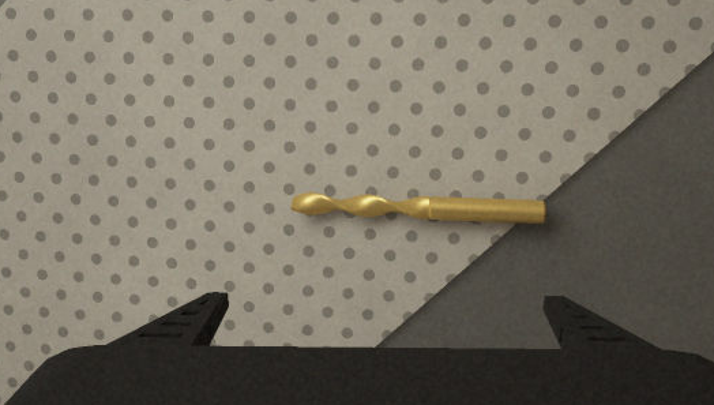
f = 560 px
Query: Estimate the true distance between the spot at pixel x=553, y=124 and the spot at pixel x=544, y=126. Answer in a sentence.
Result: A string stretched from the spot at pixel x=553, y=124 to the spot at pixel x=544, y=126 would measure 0.4 cm.
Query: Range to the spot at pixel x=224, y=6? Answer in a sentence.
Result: The spot at pixel x=224, y=6 is at a depth of 22.5 cm.
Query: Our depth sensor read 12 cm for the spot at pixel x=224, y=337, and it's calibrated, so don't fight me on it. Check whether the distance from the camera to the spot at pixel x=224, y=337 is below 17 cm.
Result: yes
